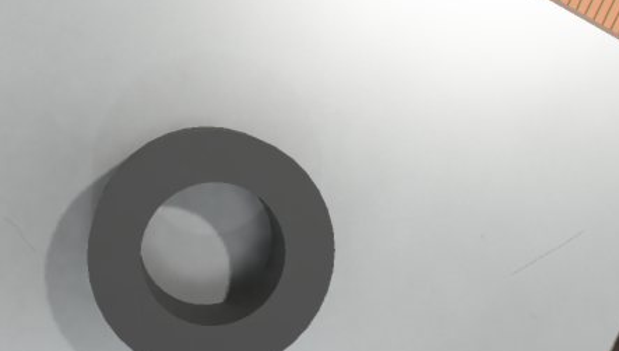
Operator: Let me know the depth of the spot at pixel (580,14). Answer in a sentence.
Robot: The camera is 22.4 cm from the spot at pixel (580,14).
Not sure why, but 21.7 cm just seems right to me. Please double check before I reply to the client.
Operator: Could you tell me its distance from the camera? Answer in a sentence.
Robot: The spot at pixel (580,14) sits about 22.4 cm away.
